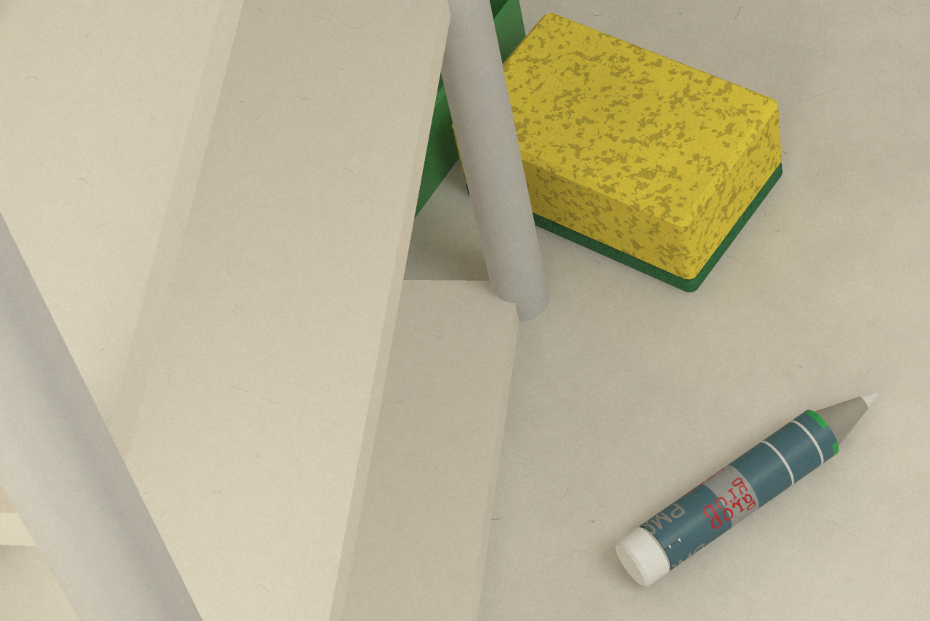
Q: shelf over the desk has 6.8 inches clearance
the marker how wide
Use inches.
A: 0.6
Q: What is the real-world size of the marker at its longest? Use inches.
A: 3.8
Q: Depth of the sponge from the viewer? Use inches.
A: 28.8
